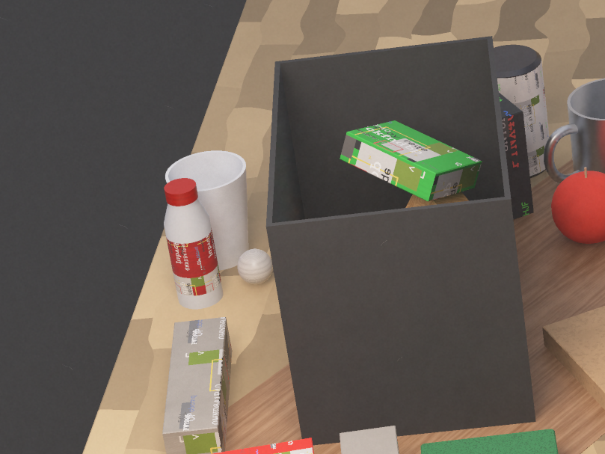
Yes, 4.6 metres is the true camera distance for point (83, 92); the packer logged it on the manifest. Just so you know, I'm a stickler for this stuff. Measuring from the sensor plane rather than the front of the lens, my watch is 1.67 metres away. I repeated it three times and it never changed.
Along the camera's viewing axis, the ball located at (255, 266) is 2.54 metres out.
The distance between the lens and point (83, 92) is 4.6 metres.
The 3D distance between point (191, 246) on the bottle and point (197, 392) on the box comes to 0.22 metres.
